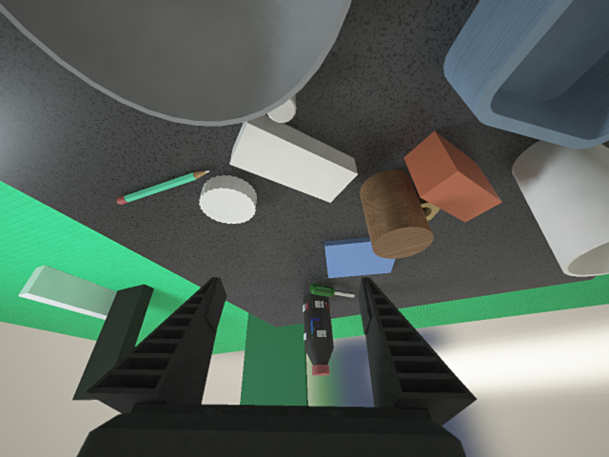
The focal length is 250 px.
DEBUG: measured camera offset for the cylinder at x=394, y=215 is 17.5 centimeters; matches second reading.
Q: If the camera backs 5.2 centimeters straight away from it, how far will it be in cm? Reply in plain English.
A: That comes to 22.7 centimeters.
